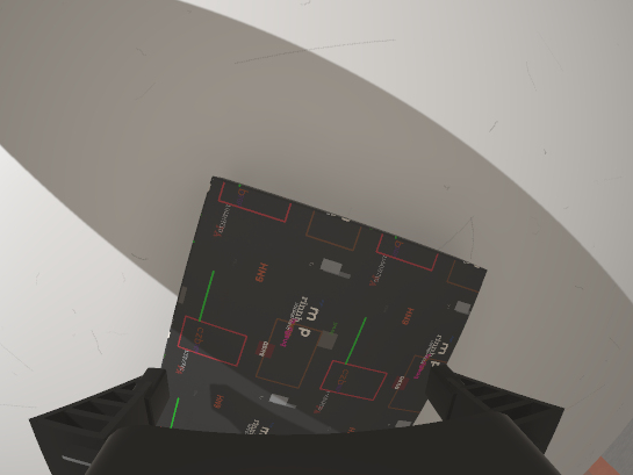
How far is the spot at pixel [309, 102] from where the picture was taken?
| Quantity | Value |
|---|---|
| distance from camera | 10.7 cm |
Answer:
10.7 cm
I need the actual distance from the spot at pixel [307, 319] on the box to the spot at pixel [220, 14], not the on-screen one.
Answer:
10.6 cm
